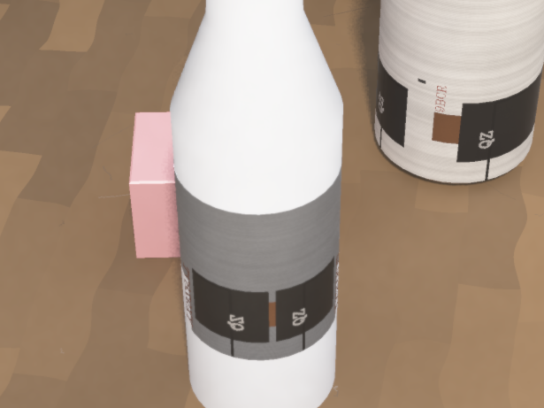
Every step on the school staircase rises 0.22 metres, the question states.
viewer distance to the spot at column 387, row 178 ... 0.673 metres.
